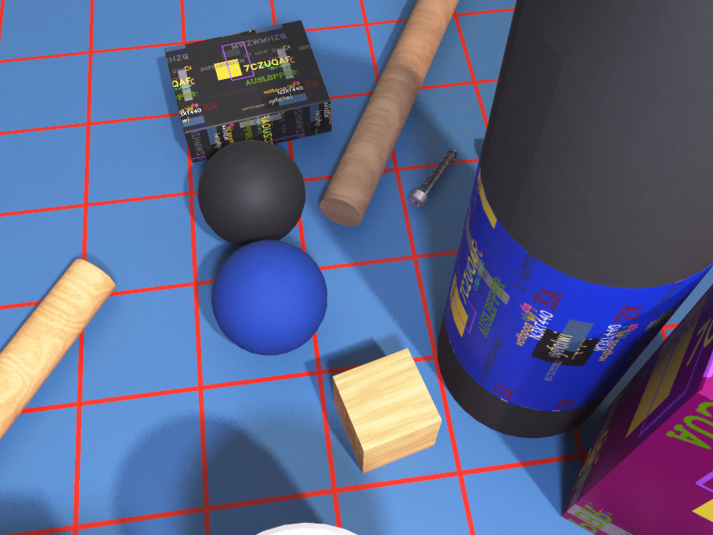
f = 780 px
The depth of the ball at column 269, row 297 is 35.6cm.
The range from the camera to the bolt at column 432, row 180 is 44.5cm.
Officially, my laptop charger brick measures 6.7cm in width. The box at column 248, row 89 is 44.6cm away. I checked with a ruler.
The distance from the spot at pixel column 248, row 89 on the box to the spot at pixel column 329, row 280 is 12.2cm.
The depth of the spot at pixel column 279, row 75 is 45.1cm.
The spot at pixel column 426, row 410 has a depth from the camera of 34.3cm.
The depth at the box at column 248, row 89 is 44.6cm.
